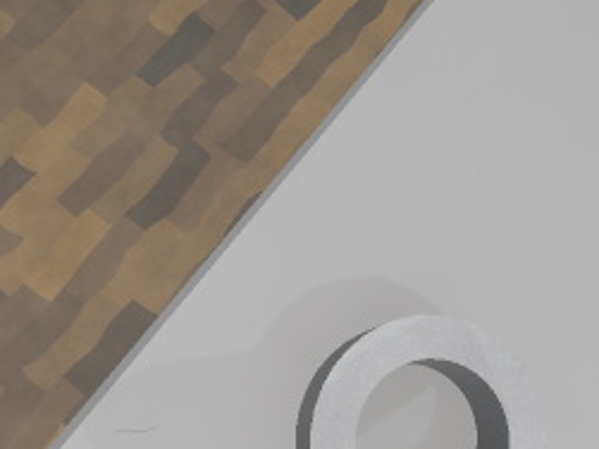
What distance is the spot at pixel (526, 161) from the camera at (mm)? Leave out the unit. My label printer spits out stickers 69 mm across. 205
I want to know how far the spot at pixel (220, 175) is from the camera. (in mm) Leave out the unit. 1136
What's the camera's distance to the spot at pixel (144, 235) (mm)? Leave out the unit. 1105
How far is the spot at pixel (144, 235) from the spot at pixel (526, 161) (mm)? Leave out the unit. 934
